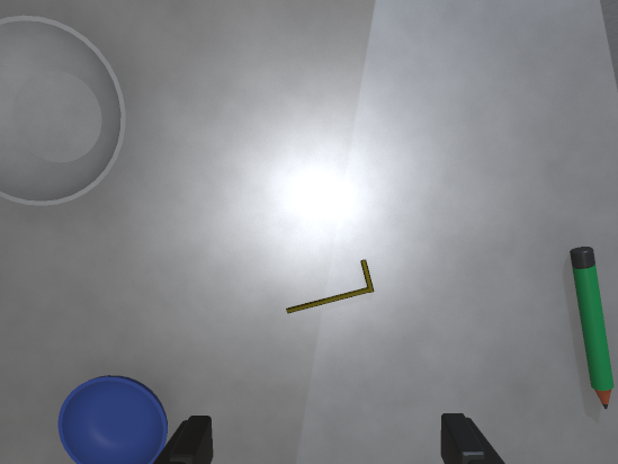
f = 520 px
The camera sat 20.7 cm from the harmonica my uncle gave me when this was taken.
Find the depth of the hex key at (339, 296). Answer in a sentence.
The camera is separated from the hex key at (339, 296) by 38.1 cm.
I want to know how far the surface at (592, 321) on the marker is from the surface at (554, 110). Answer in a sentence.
The surface at (592, 321) on the marker and the surface at (554, 110) are 15.3 cm apart.
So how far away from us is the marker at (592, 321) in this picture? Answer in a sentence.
The distance from the camera to the marker at (592, 321) is 37 cm.
